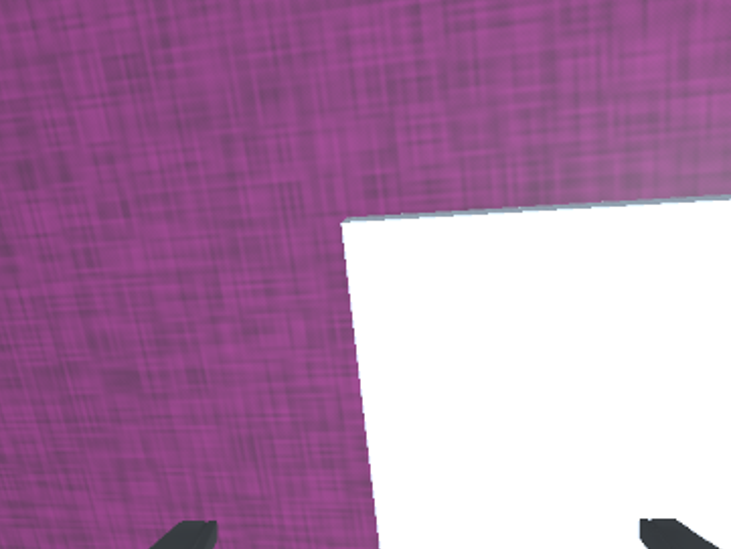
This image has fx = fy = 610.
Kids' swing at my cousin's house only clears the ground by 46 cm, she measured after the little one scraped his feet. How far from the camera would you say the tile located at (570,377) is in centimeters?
Roughly 16 cm from the viewpoint.

